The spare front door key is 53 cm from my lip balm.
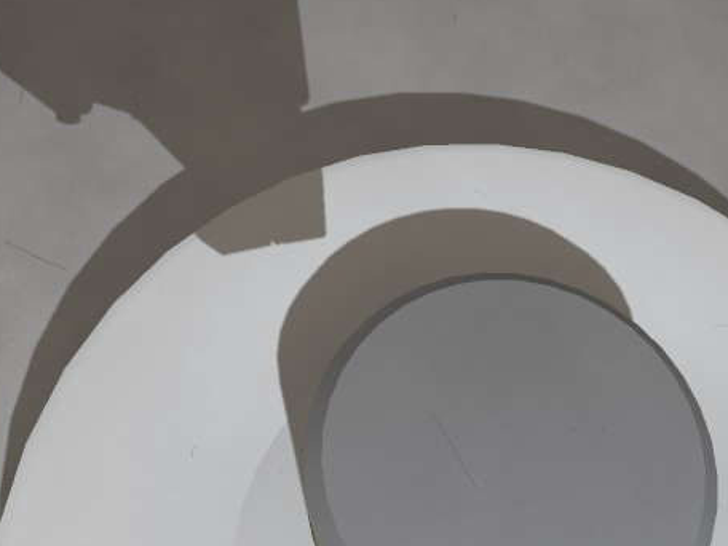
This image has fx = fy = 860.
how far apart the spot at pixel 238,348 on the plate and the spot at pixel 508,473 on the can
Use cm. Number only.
7.5
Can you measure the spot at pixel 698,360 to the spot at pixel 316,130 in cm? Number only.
12.5
